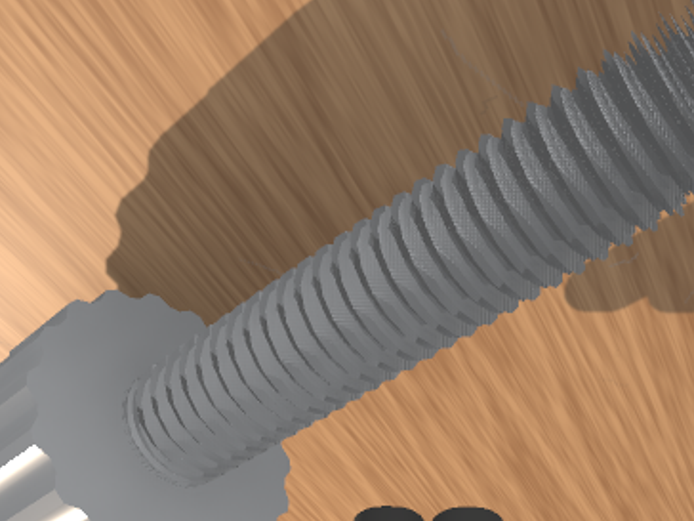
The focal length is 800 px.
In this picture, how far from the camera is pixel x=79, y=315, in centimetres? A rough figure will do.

12 cm.

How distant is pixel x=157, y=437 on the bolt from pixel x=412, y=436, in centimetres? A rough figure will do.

6 cm.

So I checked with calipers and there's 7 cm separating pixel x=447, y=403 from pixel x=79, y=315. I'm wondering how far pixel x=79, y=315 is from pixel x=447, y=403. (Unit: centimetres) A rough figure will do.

7 cm.

